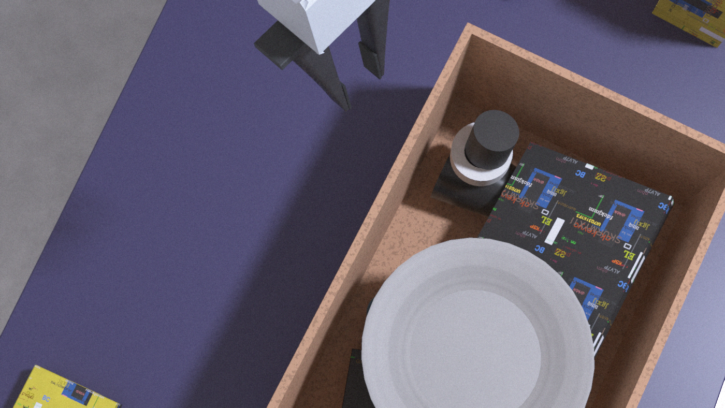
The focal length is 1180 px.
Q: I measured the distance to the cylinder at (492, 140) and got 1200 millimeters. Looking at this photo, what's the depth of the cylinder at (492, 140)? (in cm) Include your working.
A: Depth ≈ 120.0 cm, as given
There's nothing to calculate: the depth is 120.0 cm.
